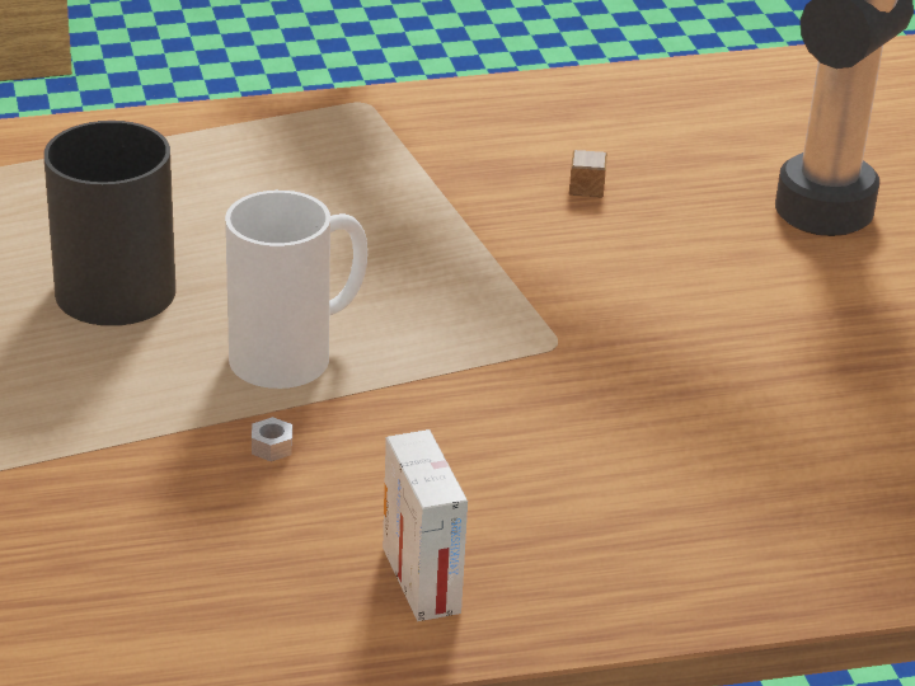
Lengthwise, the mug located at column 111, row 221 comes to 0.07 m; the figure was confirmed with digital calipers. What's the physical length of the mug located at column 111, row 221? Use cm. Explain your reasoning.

Physical size = 7.0 cm, as given
There's nothing to calculate: the length is 7.0 cm.
